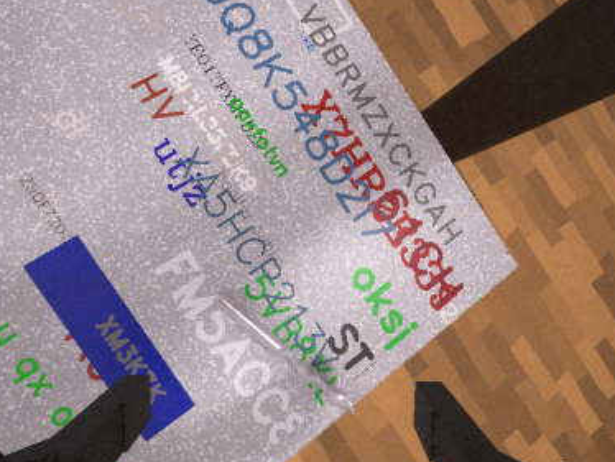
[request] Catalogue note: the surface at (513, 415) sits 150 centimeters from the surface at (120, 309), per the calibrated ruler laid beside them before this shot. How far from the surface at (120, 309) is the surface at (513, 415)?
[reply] 150 centimeters
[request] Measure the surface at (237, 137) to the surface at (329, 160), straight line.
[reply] 6.5 centimeters
